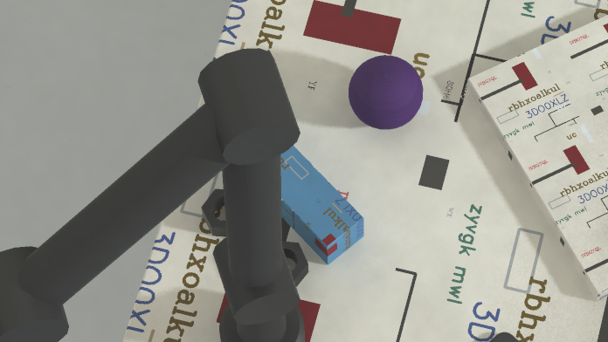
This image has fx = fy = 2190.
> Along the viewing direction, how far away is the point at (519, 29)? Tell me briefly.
The point at (519, 29) has a depth from the camera of 2.09 m.
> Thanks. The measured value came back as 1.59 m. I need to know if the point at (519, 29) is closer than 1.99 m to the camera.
Yep.
